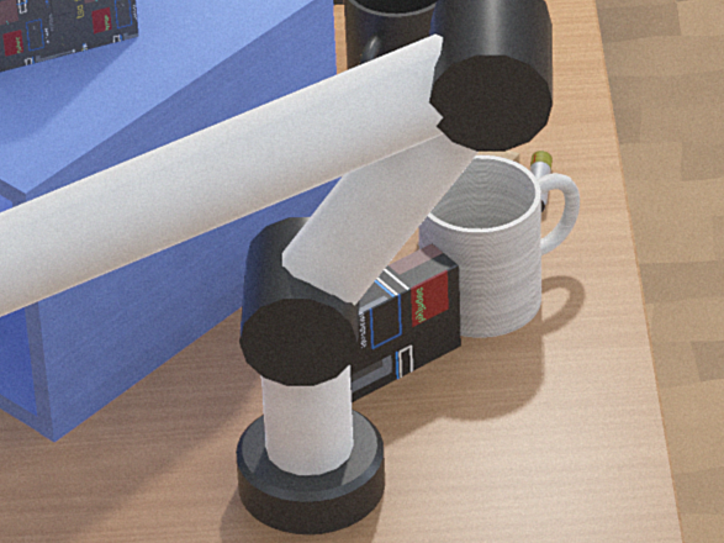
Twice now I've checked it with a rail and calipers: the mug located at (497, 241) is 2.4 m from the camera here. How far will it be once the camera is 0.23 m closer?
That would be 2.17 m.

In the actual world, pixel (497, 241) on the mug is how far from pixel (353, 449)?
0.17 m

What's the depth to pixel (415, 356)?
It's 2.42 m away.

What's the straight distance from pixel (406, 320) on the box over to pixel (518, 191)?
Straight line: 0.12 m.

